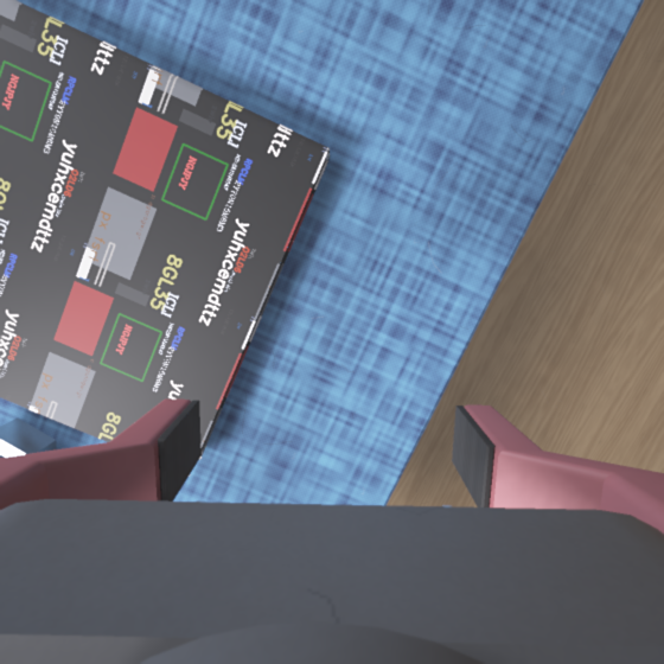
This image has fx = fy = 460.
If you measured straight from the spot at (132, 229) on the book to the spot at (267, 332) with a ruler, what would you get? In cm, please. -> 7.7 cm
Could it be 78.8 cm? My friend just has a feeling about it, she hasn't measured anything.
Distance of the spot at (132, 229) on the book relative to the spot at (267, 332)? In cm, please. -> 7.7 cm
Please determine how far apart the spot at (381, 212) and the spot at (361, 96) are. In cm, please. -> 5.3 cm
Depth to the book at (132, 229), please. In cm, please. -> 20.1 cm
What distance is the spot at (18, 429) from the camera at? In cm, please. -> 22.8 cm
